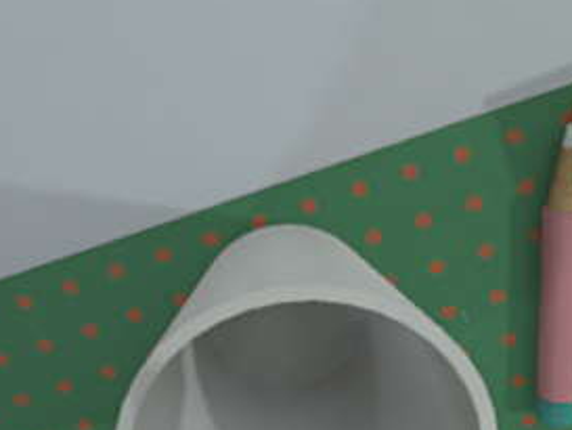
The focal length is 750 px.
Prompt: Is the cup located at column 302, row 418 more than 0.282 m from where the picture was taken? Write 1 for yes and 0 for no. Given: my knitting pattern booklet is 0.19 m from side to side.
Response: 0

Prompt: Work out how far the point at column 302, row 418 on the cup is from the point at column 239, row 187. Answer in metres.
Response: 0.067 m

